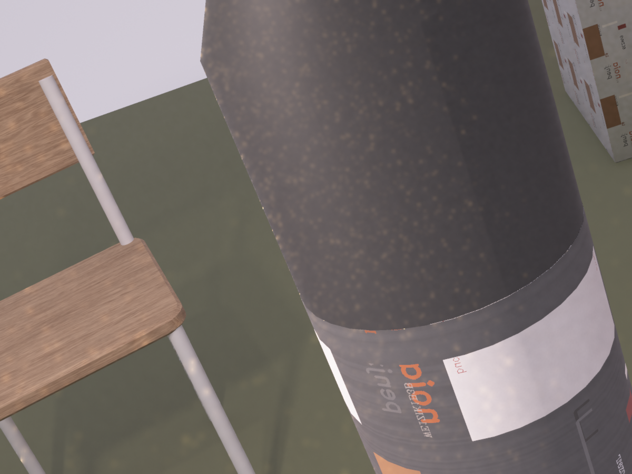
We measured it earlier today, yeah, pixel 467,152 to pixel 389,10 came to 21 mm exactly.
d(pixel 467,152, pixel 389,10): 21 mm
